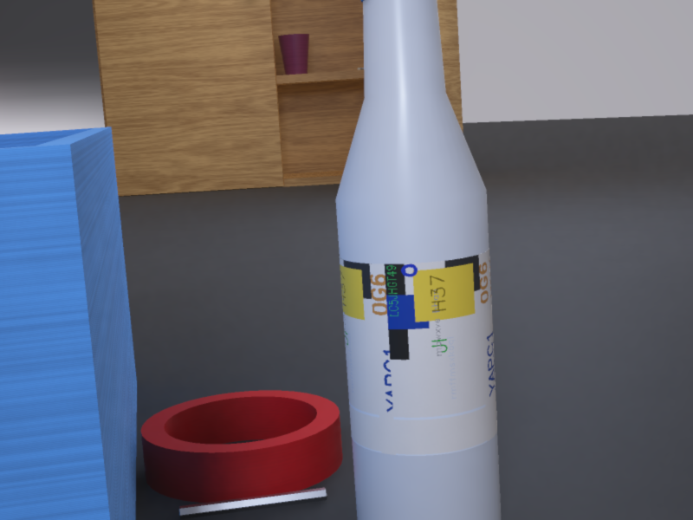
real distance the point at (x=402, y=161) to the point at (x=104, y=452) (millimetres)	159
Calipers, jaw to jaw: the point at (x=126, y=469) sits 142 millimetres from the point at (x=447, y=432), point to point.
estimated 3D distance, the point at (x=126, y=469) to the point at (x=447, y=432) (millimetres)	142
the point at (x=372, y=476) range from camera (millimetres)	439
